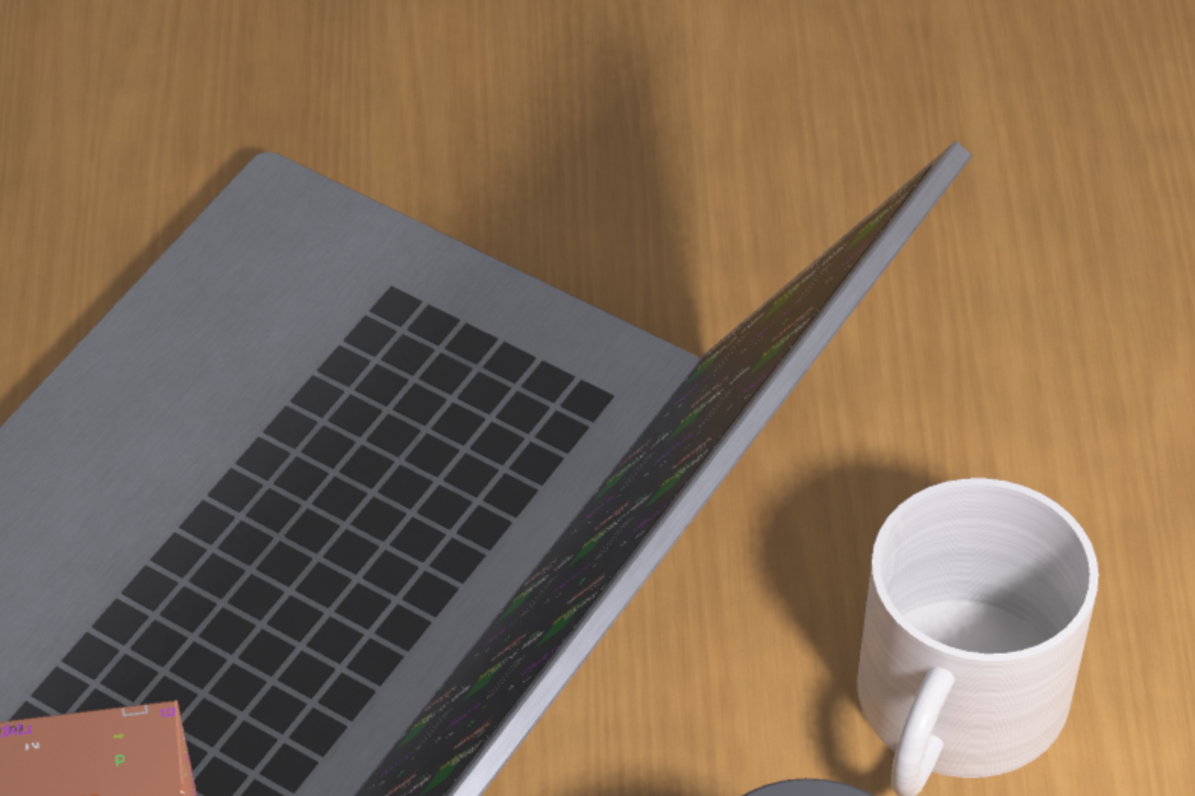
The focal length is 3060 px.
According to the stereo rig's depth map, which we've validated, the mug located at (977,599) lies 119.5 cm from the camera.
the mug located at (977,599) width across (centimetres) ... 7.8
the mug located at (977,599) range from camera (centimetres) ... 119.5
